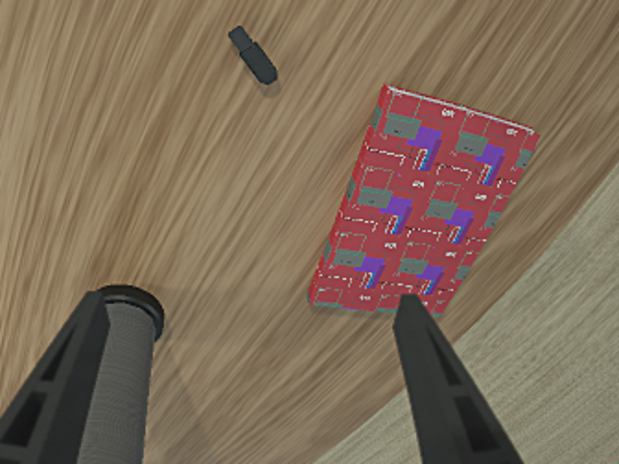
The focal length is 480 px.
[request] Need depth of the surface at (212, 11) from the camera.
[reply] 0.335 m
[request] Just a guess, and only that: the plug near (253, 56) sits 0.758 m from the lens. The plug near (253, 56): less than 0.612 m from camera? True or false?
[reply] True
